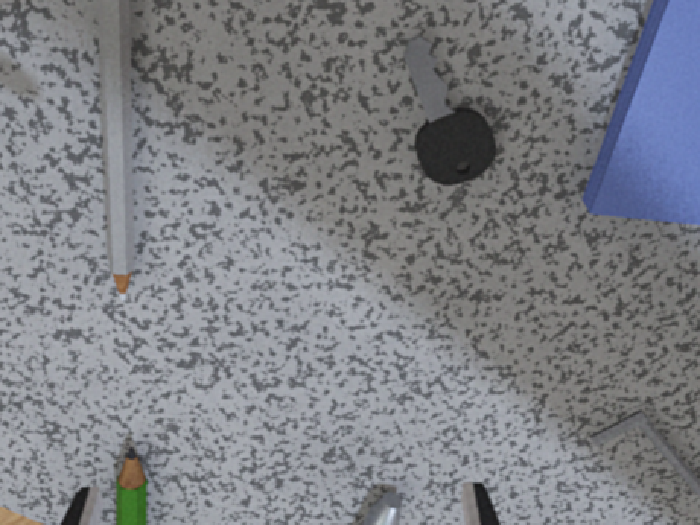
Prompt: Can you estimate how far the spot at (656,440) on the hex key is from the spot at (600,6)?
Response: Estimated: 16 cm.

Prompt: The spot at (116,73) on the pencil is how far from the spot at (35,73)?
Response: roughly 2.4 cm

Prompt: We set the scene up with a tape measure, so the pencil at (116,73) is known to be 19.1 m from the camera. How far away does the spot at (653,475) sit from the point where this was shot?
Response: I'd estimate 29.8 cm.

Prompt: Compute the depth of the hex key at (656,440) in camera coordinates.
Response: Depth: 28.1 cm.

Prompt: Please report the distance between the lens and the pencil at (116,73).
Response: About 19.1 cm, going by the photo. Is 19.1 m a typo?

